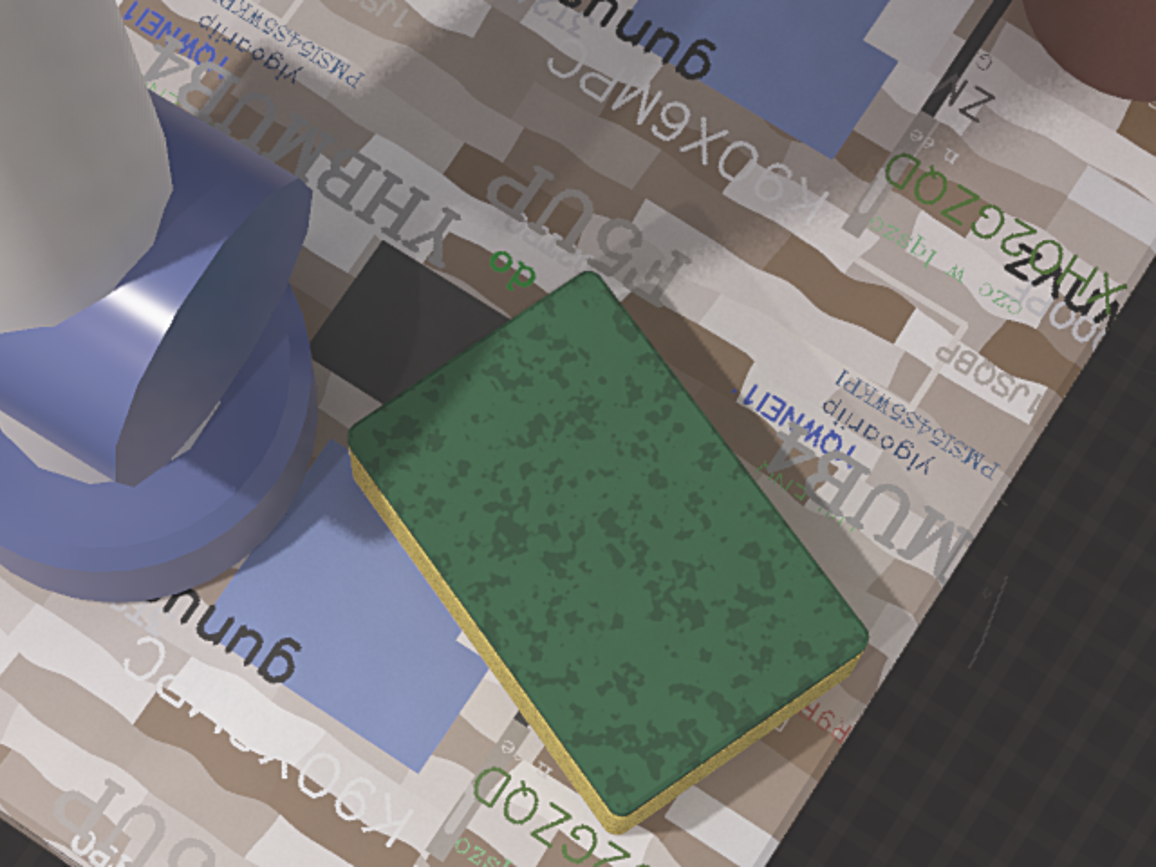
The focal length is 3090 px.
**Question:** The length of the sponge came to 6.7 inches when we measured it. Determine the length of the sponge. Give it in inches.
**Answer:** 6.7 inches

